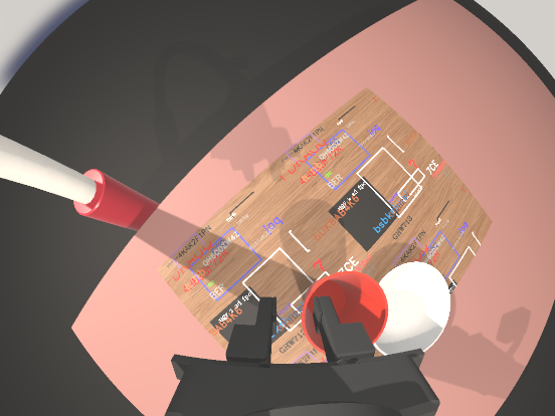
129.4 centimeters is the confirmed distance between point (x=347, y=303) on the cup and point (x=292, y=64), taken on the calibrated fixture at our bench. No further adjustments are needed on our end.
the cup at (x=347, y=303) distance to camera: 30.7 centimeters
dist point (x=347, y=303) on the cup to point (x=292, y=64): 129.4 centimeters
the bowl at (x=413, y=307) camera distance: 30.8 centimeters
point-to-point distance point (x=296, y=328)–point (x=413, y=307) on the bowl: 18.7 centimeters
